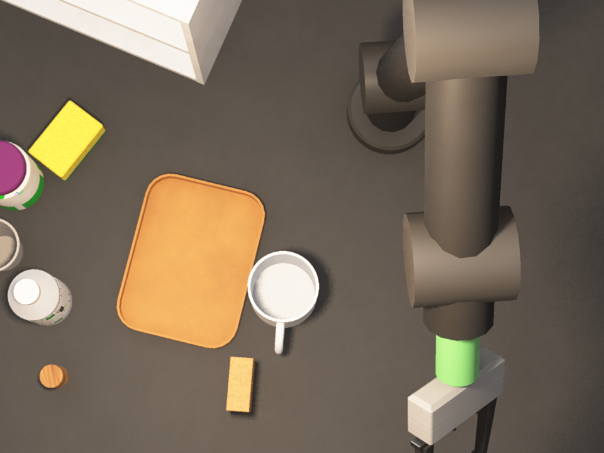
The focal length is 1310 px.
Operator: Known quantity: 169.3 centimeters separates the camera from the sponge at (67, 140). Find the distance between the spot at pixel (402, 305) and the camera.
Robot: Depth: 170.3 centimeters.
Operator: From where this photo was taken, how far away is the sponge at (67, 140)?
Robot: The camera is 169.3 centimeters from the sponge at (67, 140).
